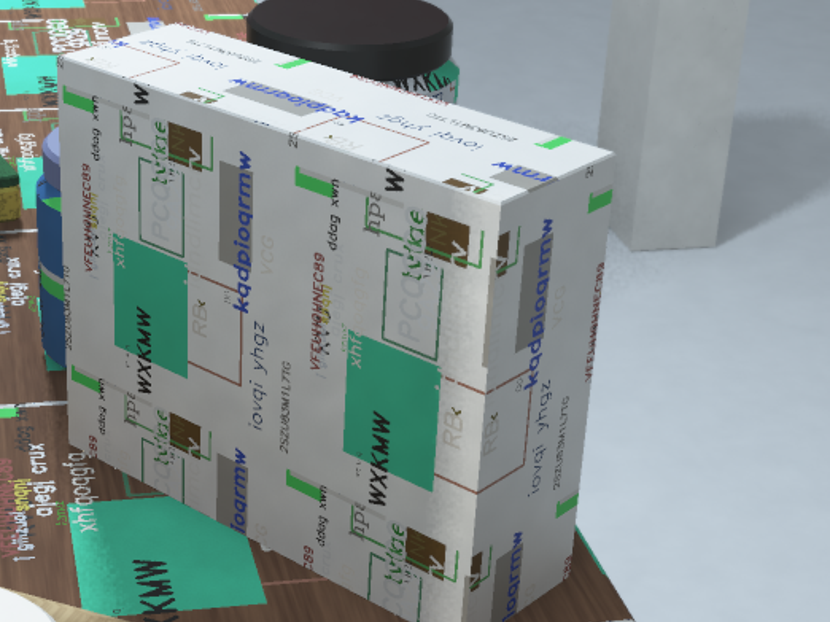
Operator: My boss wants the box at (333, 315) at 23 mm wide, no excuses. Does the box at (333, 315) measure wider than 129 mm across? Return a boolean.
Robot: True
